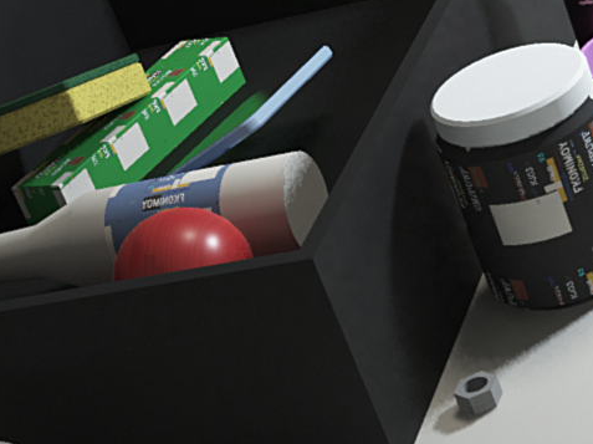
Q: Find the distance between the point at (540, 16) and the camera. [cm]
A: 124.5 cm.
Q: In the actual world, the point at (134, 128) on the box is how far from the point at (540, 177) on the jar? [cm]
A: 43.3 cm.
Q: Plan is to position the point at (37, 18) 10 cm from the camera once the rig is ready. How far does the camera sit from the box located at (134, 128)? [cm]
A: 135.1 cm.
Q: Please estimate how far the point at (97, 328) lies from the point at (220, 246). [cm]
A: 13.8 cm.
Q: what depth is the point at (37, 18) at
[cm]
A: 147.2 cm.
